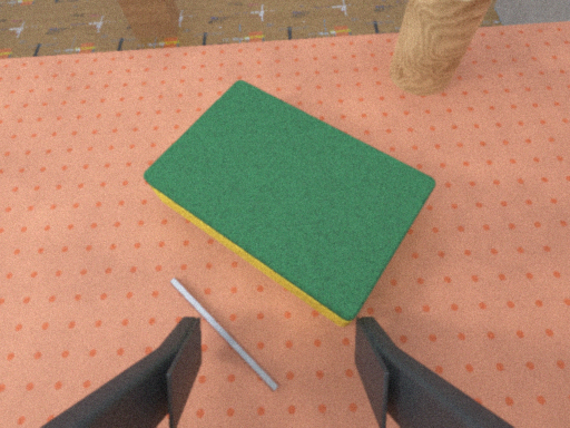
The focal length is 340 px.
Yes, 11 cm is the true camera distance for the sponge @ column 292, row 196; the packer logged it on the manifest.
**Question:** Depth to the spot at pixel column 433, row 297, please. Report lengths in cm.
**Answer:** 11 cm

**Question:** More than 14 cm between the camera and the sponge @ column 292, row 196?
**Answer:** No

